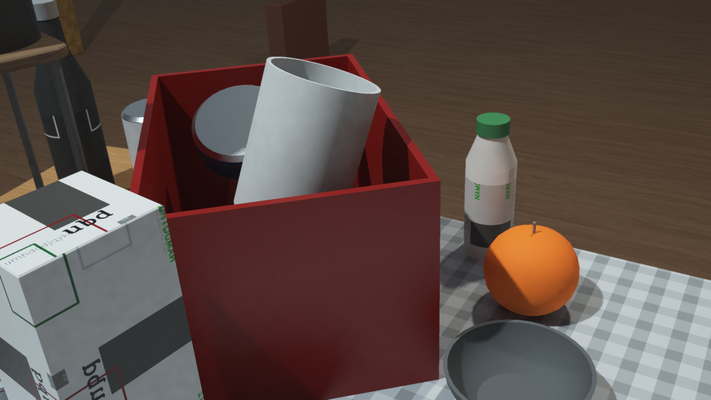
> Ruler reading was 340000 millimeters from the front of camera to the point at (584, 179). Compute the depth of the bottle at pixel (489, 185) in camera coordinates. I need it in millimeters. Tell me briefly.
Roughly 632 millimeters.
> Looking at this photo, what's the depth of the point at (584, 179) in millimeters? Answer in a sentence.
I think there's been a mix-up: it looks like 2203 millimeters, not 340000 millimeters.
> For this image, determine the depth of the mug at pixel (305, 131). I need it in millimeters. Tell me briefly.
Depth: 465 millimeters.
